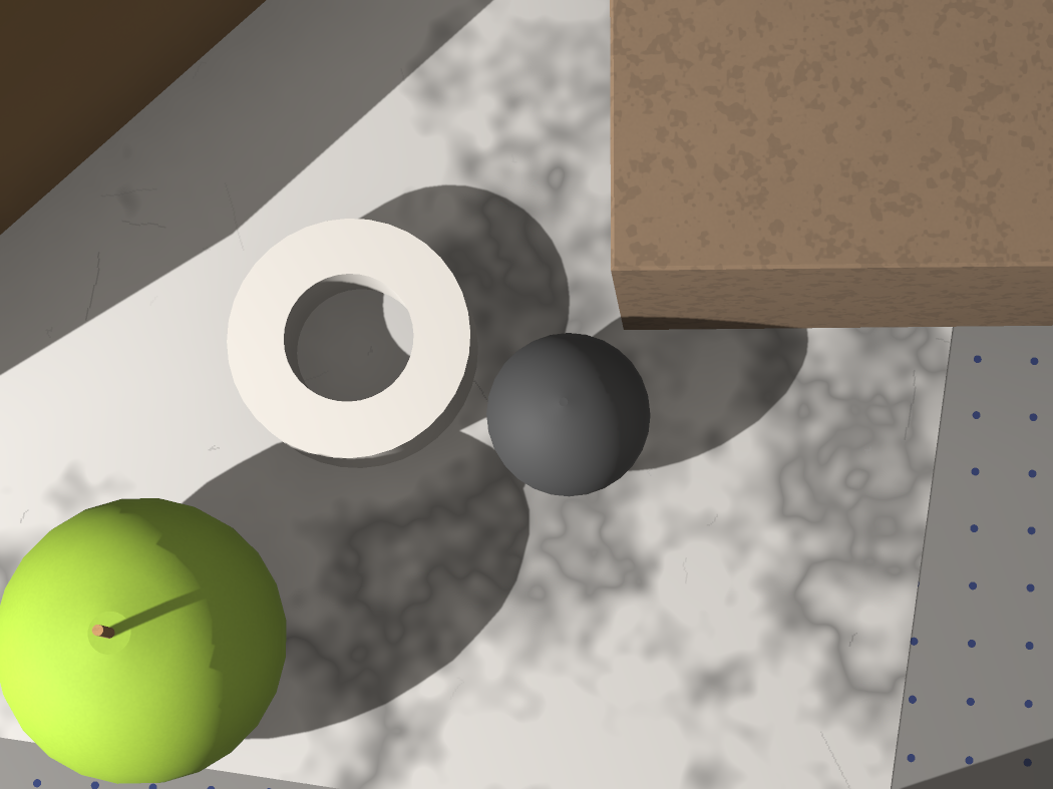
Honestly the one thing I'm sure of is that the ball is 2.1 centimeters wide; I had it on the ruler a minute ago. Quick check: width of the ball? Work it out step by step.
Physical span = 2.1 cm (as stated)
So the width is 2.1 cm.
